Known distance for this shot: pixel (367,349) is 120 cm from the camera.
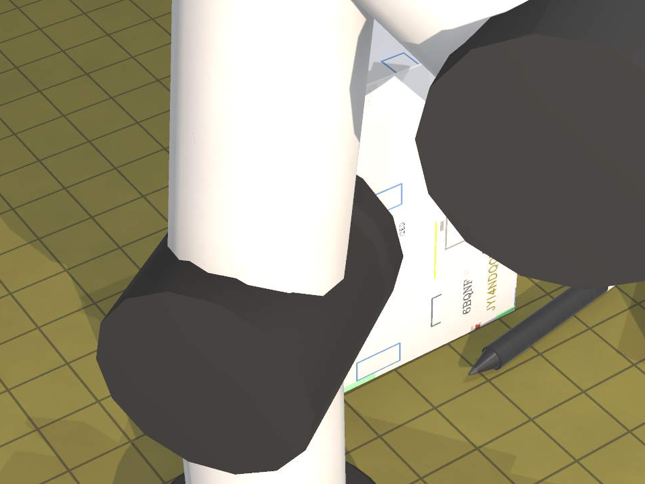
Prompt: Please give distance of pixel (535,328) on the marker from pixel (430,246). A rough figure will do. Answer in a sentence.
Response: I get 12 cm.

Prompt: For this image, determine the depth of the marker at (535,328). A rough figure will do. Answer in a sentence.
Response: That's 124 cm.

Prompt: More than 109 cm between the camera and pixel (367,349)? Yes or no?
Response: yes

